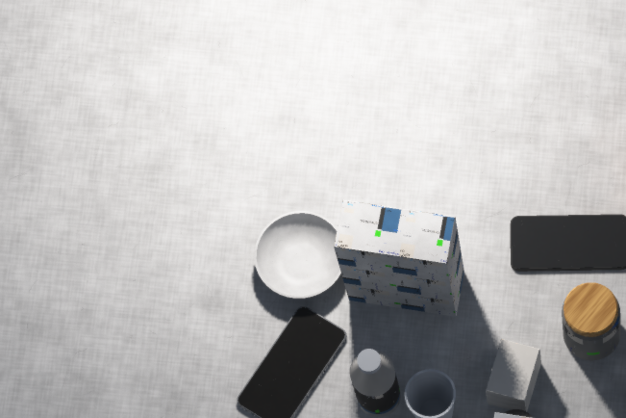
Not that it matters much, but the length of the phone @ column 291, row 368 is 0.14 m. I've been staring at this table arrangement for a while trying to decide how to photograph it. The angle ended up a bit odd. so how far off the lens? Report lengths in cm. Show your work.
Physical size = 14.0 cm (as stated)
Endpoints: (258, 417), (325, 318)
Apparent size = sqrt((325 - 258)**2 + (417 - 318)**2) = 120 px
Focal length ~ 3200 px
Depth = focal length * physical size / apparent size = 3200 * 14.0 / 120 = 373.3 cm
